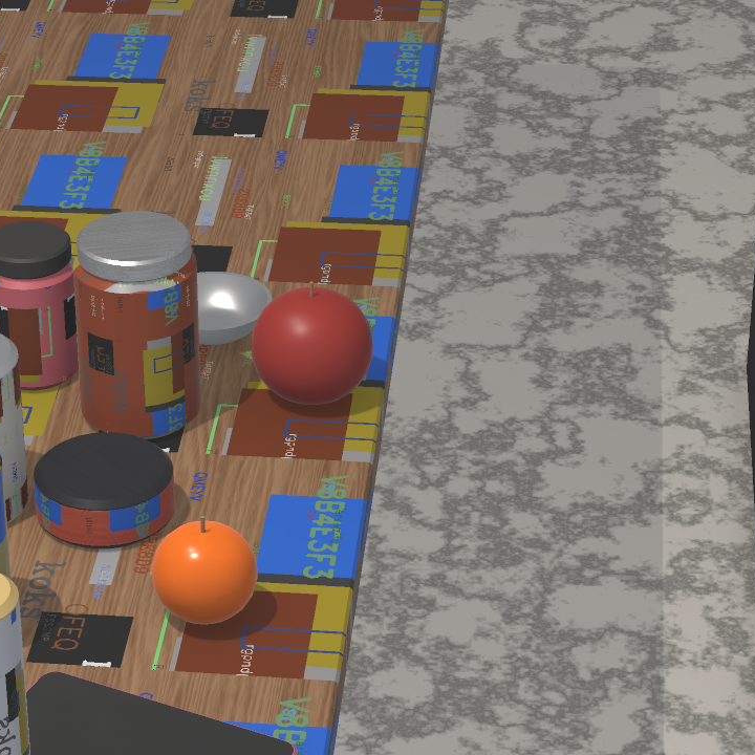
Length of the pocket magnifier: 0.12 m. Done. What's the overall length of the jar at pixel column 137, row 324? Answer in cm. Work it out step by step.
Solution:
Depth ≈ 179.4 cm
Endpoints: (133, 211), (140, 436)
Span in the image = √((140 - 133)² + (436 - 211)²) = 225 px
Focal length ≈ 2830 px
Real span = depth × span in the image / focal length = 179.4 × 225 / 2830 = 14.3 cm
